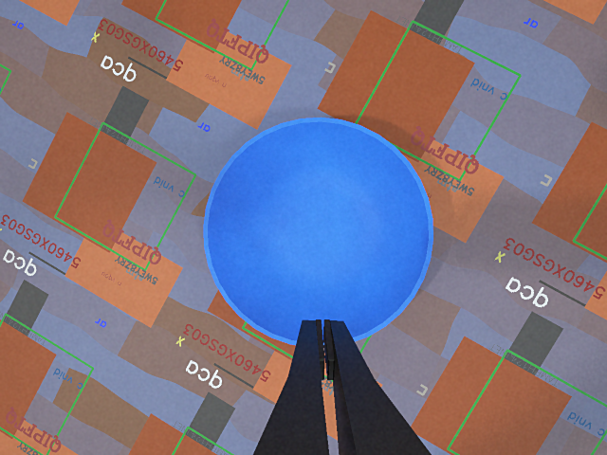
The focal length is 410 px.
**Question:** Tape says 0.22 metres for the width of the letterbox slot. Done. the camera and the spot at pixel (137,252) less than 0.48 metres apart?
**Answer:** yes

